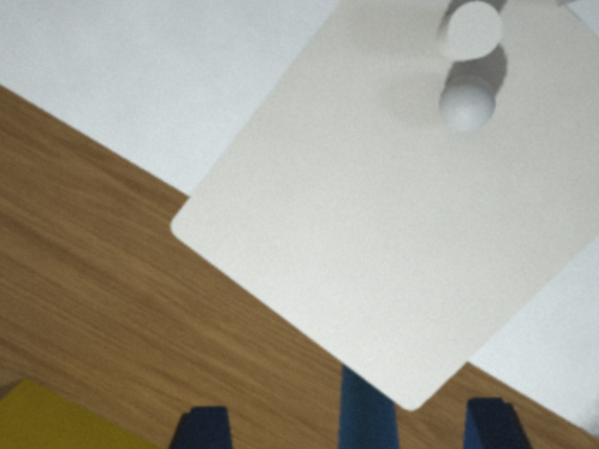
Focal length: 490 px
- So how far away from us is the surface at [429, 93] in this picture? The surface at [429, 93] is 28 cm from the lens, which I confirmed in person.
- 28 cm.
